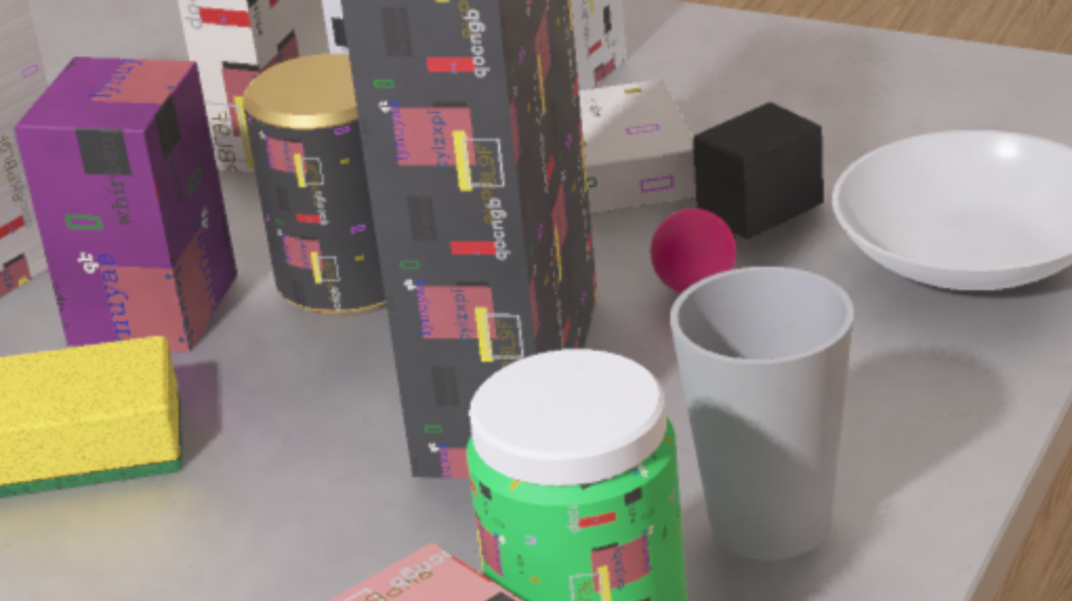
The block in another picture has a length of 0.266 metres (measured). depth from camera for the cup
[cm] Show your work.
True size ≈ 12.3 cm
Opposite edges: (761, 267), (761, 557)
Apparent size = 557 − 267 = 290 px
Focal length ≈ 2400 px
Depth = focal length × true size / apparent size = 2400 × 12.3 / 290 = 101.8 cm
